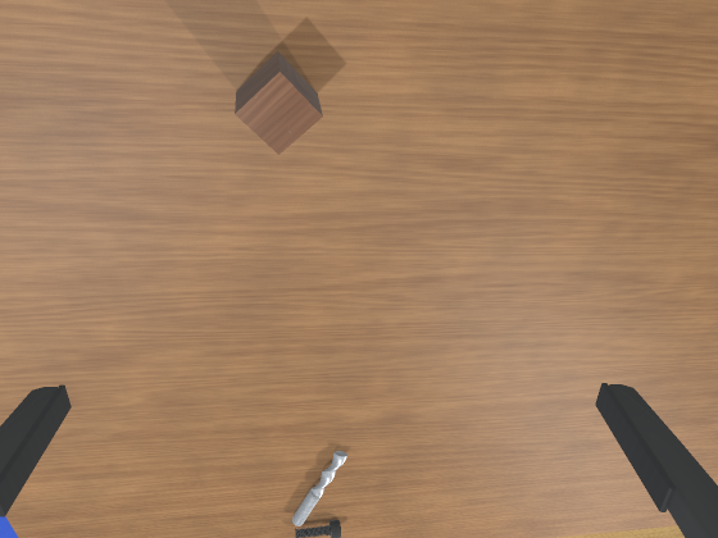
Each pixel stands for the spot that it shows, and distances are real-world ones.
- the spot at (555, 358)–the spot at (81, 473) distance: 0.436 metres
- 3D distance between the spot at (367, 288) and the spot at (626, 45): 0.219 metres
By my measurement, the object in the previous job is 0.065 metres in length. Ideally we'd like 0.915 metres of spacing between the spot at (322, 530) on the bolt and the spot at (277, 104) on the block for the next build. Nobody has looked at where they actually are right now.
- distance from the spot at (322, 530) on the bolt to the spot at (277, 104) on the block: 0.498 metres
